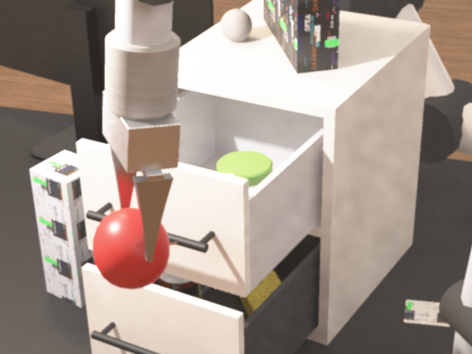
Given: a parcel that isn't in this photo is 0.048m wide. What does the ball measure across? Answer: Something like 0.04m.
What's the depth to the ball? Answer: 1.43m.
